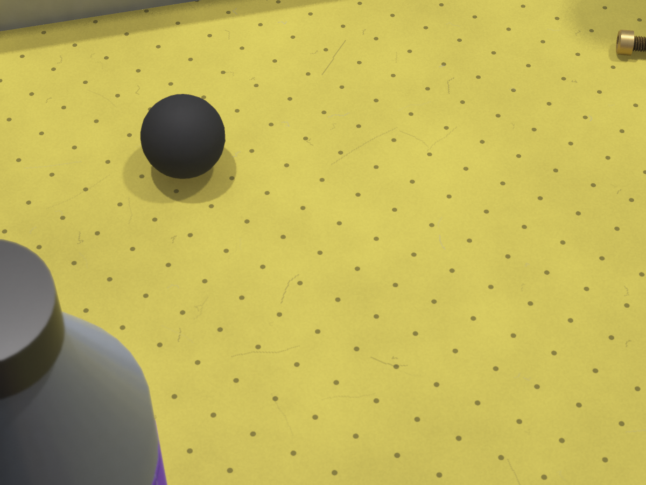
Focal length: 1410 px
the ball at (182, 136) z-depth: 469 millimeters
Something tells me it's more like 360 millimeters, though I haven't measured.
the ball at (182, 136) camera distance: 469 millimeters
